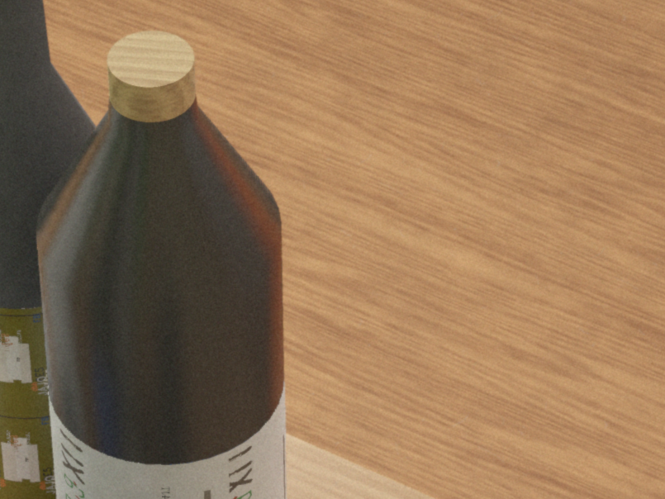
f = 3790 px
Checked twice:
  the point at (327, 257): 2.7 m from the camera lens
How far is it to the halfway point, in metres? Going by the figure you gave, it's 1.35 m.
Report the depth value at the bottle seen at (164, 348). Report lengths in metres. Depth: 1.25 m.
